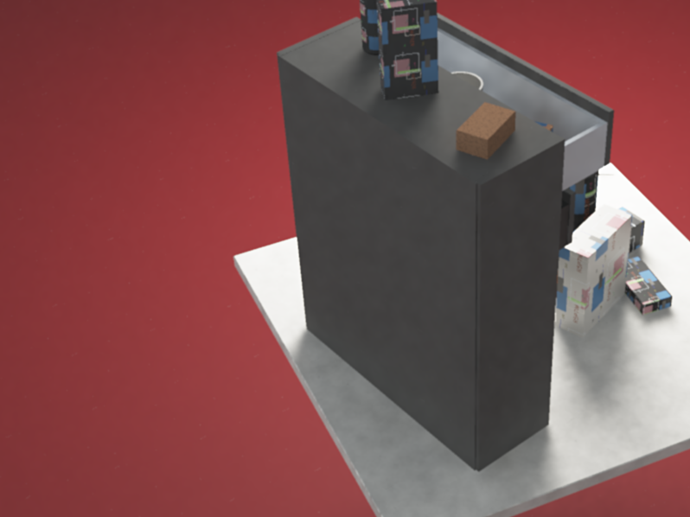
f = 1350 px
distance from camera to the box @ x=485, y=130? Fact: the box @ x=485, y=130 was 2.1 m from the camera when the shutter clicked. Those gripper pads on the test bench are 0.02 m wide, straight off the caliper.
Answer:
2.1 m.
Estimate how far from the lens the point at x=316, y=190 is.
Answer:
Approximately 2.49 m.
